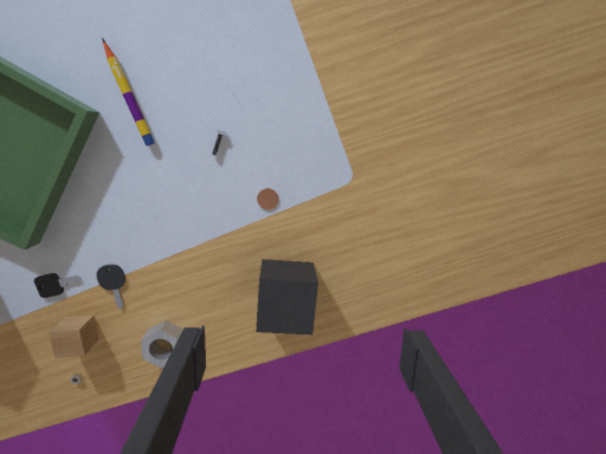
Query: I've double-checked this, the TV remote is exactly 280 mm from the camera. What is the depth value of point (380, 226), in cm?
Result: Looks like 38.4 centimetres.
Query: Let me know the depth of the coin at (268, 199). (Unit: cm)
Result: Estimated at 36.7 centimetres.
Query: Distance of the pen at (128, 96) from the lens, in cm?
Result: It's 33 centimetres away.
